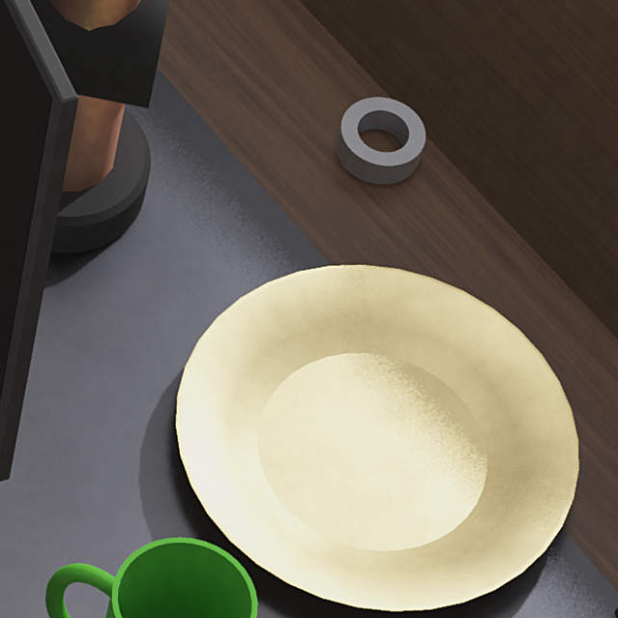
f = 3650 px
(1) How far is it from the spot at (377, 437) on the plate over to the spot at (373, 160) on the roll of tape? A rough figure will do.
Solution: Around 0.2 m
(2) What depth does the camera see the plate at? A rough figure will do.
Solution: Around 2.1 m
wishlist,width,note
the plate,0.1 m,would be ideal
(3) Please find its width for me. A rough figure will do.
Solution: Around 0.2 m
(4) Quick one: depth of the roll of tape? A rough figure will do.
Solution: Around 2.2 m
